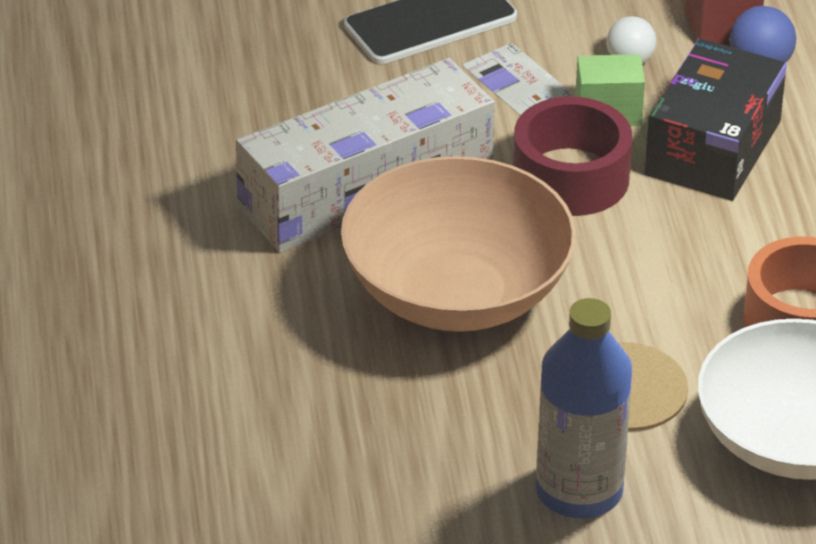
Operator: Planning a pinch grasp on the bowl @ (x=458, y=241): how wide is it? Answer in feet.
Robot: 0.6
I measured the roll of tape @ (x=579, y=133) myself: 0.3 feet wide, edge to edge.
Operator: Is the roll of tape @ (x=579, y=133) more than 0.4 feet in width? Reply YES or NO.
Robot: NO
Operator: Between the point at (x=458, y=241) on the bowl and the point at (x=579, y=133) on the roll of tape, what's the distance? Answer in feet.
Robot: 0.5
